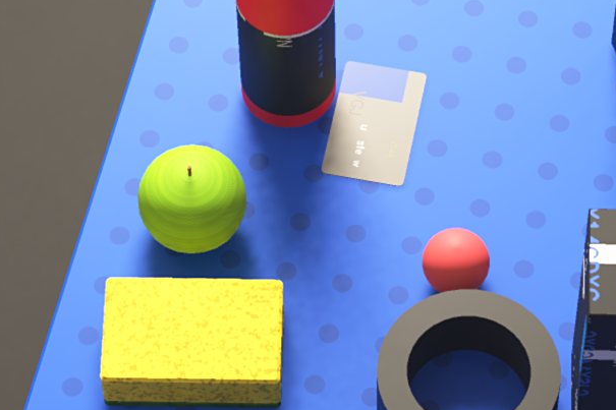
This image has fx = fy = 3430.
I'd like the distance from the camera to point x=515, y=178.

approx. 2.21 metres

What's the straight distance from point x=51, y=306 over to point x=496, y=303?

approx. 0.82 metres

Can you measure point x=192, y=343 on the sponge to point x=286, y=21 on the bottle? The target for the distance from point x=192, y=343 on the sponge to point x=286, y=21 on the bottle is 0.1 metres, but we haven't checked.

approx. 0.21 metres

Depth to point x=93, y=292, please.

approx. 2.18 metres

